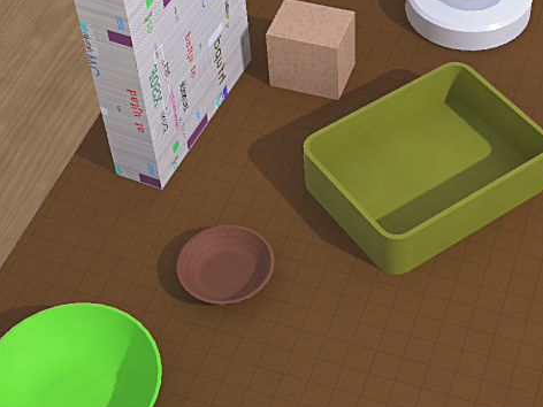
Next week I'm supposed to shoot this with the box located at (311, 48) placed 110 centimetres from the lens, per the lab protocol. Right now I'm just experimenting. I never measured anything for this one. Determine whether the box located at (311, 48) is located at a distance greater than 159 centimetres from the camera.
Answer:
no
